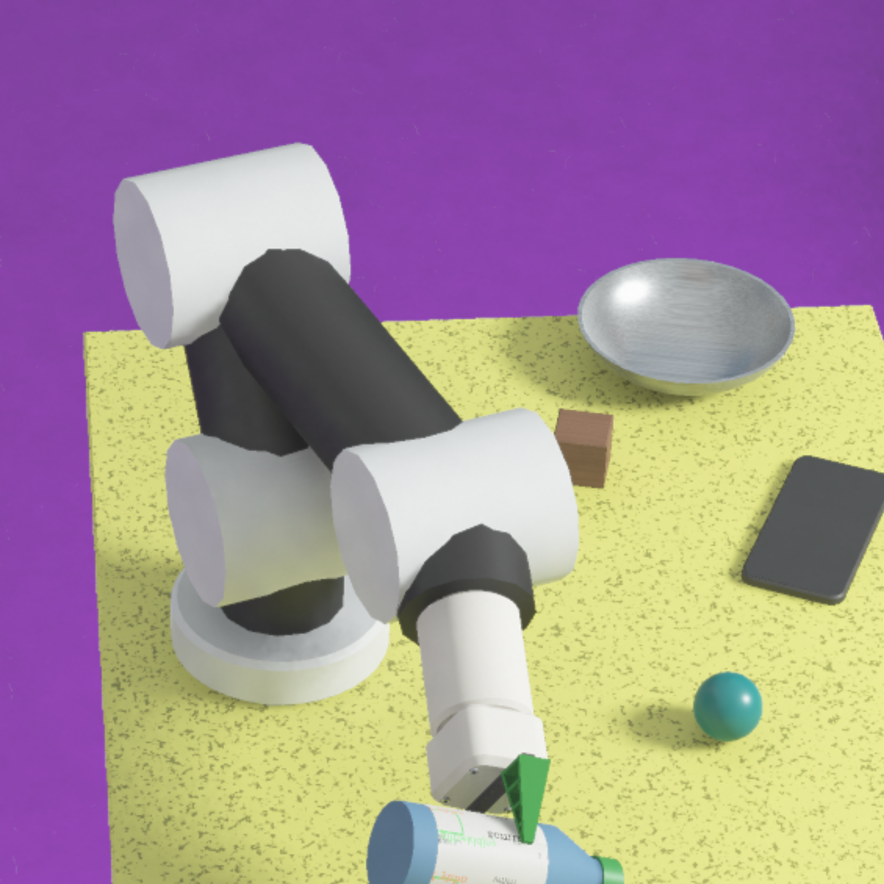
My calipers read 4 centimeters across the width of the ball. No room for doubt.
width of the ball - 4 centimeters.
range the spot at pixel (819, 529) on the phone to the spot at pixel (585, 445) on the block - 16 centimeters.
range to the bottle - 202 centimeters.
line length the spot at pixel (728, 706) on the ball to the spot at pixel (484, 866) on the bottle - 28 centimeters.
